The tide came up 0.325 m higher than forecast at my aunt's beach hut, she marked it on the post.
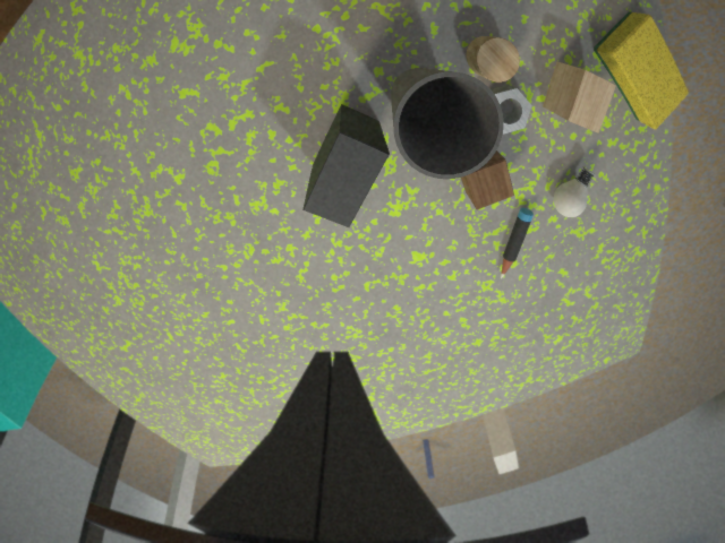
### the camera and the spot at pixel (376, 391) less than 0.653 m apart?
Yes.

